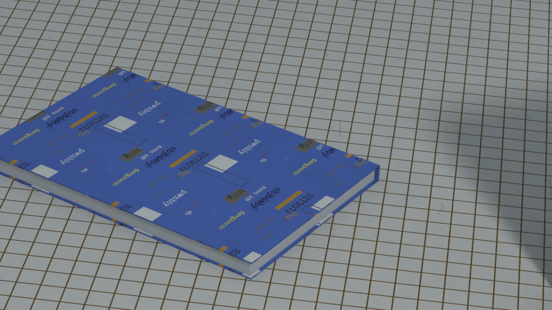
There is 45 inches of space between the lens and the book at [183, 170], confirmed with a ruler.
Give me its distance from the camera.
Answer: No need to estimate: it's 45 inches.
